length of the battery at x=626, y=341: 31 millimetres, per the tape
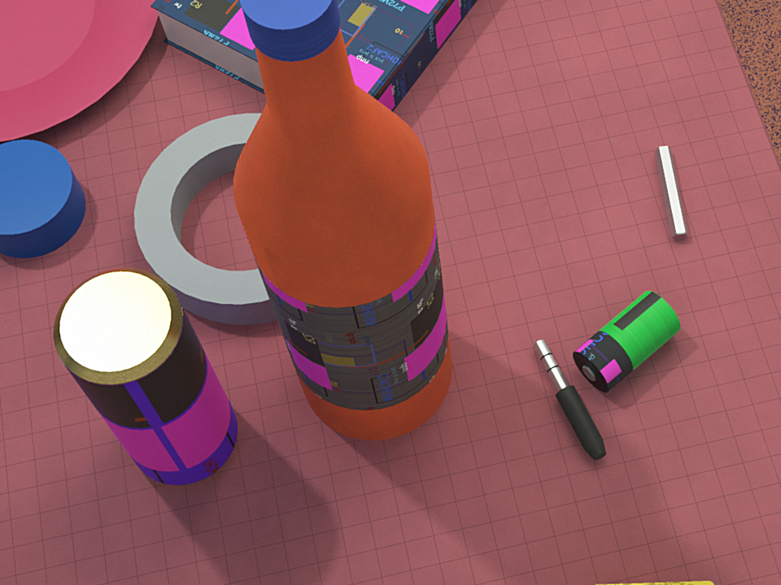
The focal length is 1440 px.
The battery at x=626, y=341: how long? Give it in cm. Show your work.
Real size ≈ 3.1 cm, as given
There's nothing to calculate: the length is 3.1 cm.
